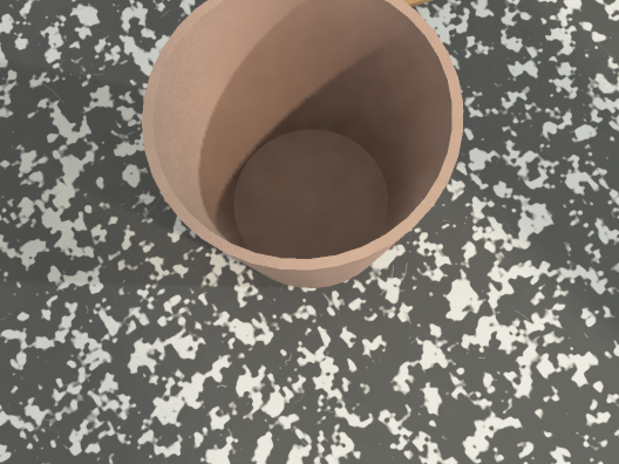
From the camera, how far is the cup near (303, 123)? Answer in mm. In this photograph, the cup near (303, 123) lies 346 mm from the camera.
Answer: 346 mm.
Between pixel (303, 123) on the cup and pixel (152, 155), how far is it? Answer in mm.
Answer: 97 mm.
